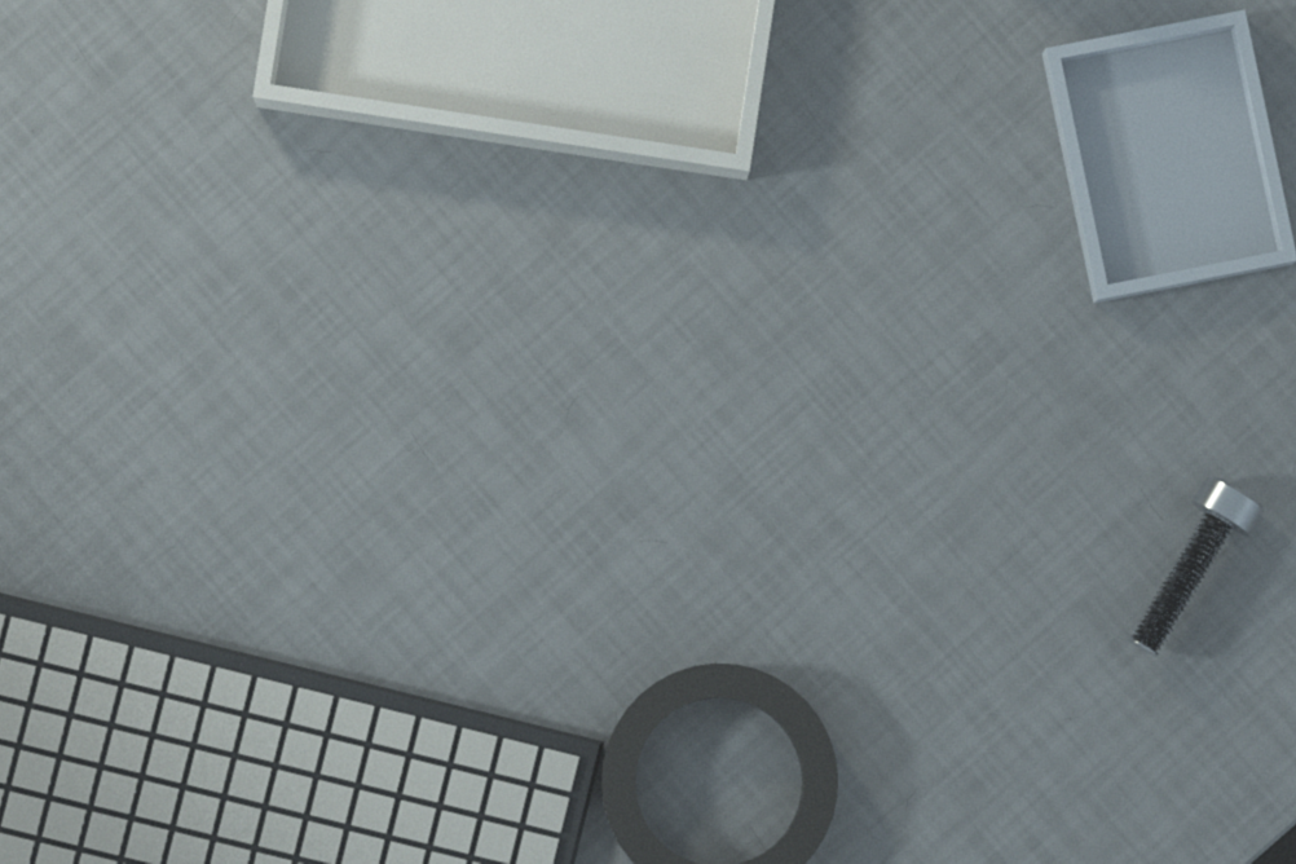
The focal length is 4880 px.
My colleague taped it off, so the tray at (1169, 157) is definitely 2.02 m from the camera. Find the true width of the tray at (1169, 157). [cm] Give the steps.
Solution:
Depth = 202.0 cm, as given
Edges: (1067, 177), (1270, 135)
Size in the image = √((1270 - 1067)² + (177 - 135)²) = 207 px
Real size = depth × size in the image / focal length = 202.0 × 207 / 4880 = 8.6 cm
